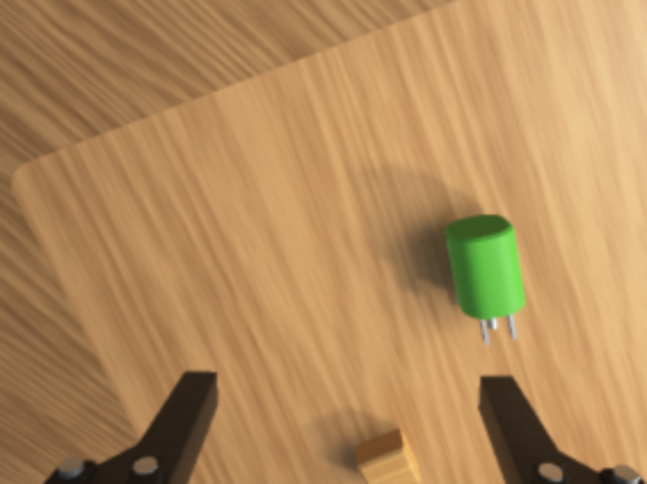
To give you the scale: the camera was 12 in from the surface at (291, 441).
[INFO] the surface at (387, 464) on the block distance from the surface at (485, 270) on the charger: 4.4 in
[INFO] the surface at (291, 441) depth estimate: 12 in
